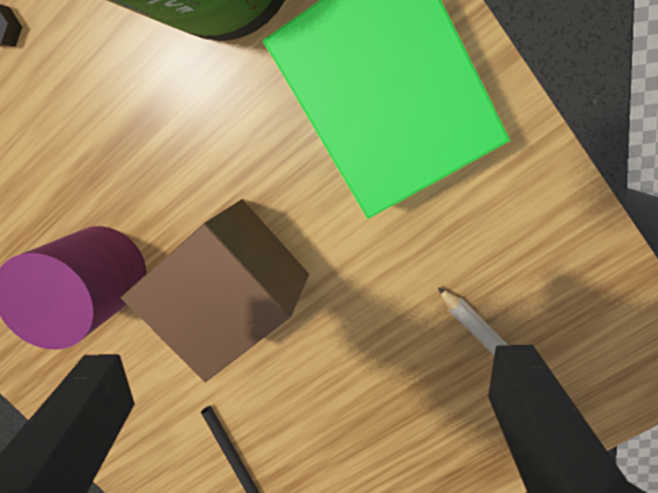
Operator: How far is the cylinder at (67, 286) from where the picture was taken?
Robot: 180 mm.
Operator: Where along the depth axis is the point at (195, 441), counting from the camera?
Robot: 251 mm.
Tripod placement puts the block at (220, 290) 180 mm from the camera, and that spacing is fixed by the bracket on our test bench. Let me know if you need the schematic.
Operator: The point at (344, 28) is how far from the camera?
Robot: 154 mm.
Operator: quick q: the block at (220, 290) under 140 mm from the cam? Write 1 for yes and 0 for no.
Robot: 0
